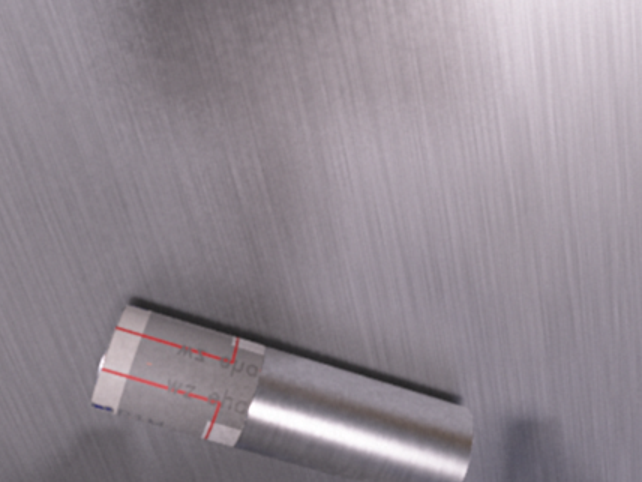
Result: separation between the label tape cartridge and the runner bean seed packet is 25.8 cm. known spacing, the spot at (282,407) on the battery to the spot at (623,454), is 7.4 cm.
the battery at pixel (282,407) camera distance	14.9 cm
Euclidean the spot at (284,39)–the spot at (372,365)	6.4 cm
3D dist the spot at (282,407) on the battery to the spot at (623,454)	7.4 cm
